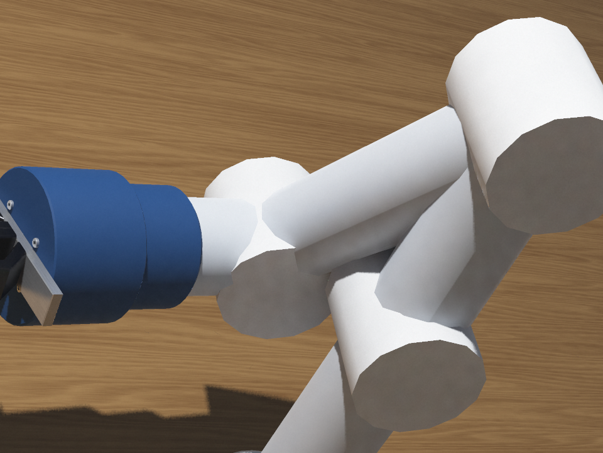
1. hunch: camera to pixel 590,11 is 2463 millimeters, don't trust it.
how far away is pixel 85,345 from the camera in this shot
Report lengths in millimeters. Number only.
955
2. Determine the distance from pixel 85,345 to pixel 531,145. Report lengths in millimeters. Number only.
408
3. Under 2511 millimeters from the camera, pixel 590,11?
yes
